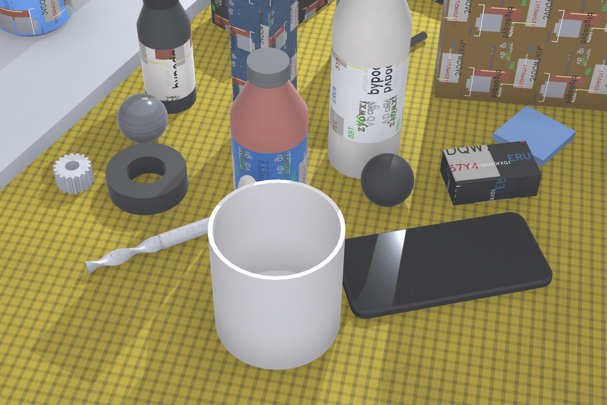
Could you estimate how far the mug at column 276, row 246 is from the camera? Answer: 0.746 m
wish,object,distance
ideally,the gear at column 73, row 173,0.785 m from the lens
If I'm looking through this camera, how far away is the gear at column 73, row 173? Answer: 0.817 m
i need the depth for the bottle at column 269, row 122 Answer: 0.715 m
